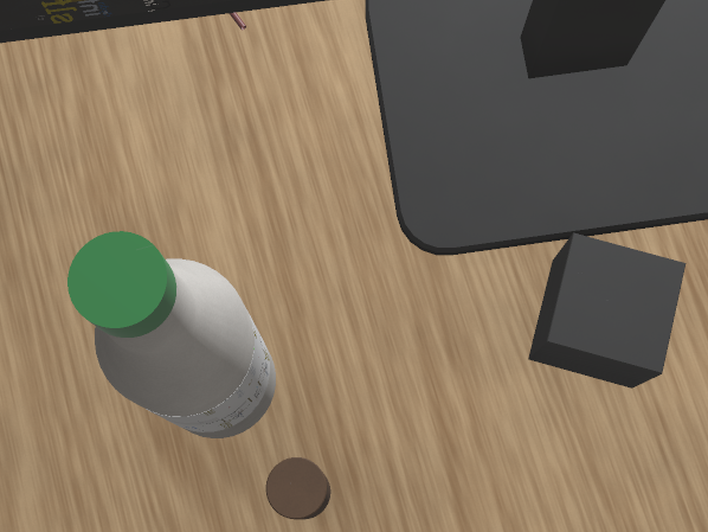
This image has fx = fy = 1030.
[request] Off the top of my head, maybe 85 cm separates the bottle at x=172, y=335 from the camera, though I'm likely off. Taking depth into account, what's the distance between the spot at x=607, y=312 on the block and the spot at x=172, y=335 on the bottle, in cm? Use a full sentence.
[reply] From the spot at x=607, y=312 on the block to the spot at x=172, y=335 on the bottle it is 23 cm.
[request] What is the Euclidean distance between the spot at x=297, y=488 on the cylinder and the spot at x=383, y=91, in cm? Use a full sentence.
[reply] Measured in 3D, the distance from the spot at x=297, y=488 on the cylinder to the spot at x=383, y=91 is 22.6 cm.
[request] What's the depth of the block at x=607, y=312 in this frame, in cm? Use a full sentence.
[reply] The z-distance from the camera to the block at x=607, y=312 is 48.6 cm.
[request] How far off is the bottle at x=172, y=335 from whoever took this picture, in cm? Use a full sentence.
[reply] The camera sees the bottle at x=172, y=335 at a depth of 34.3 cm.
